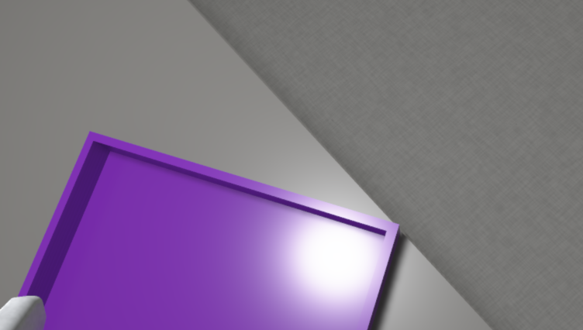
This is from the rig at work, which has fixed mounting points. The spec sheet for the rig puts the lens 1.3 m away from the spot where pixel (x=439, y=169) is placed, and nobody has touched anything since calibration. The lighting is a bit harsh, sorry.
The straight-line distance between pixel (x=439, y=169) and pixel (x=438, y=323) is 0.872 m.
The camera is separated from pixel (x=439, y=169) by 1.3 m.
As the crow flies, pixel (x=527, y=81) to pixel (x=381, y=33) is 0.353 m.
